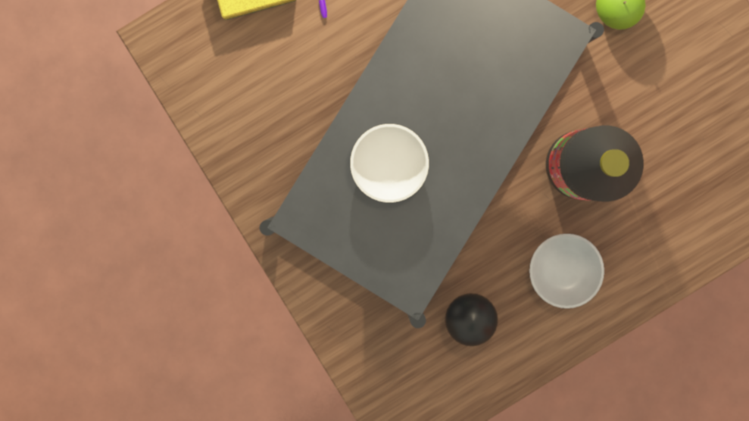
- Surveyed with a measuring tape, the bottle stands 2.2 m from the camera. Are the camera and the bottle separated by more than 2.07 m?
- yes
